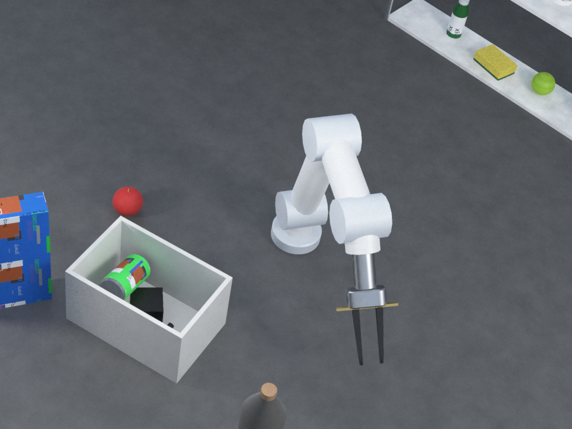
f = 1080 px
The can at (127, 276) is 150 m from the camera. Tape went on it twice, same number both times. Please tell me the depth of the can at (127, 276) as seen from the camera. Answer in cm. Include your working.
150 m can't be right, so I'll go by the picture.
Real size ≈ 6.4 cm
Endpoints: (116, 266), (136, 287)
Apparent size = sqrt((136 - 116)^2 + (287 - 266)^2) = 29 px
Depth = focal length * real size / apparent size = 1080 * 6.4 / 29 = 238.3 cm
